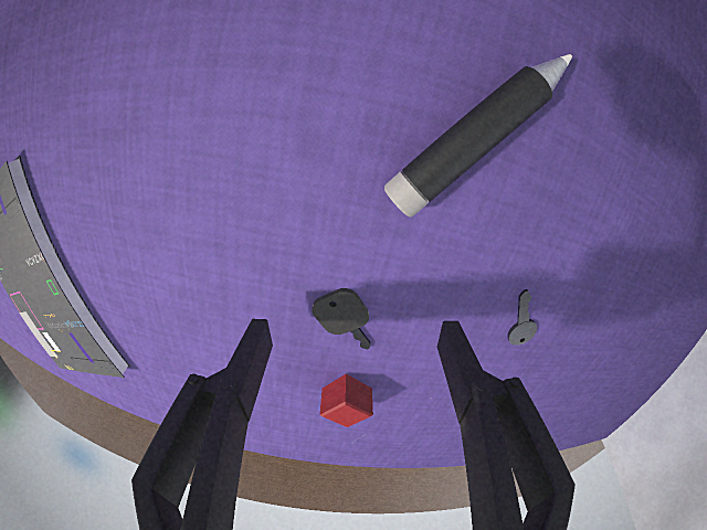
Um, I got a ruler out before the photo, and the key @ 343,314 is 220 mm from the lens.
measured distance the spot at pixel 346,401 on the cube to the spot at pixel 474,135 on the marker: 221 mm
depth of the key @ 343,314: 220 mm
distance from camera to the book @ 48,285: 196 mm
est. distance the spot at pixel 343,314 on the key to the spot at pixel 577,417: 476 mm
